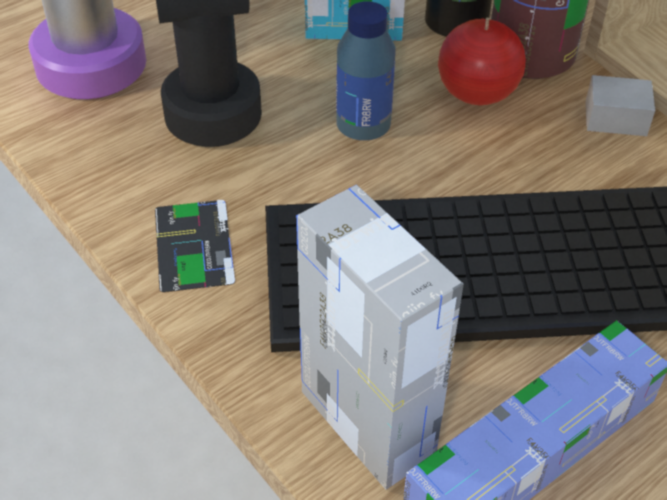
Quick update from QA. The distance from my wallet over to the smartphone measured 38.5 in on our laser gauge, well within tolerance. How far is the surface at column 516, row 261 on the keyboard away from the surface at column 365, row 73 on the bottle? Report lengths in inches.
7.4 in
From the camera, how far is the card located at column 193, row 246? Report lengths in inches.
29.3 in
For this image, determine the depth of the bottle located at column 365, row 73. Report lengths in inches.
30.5 in
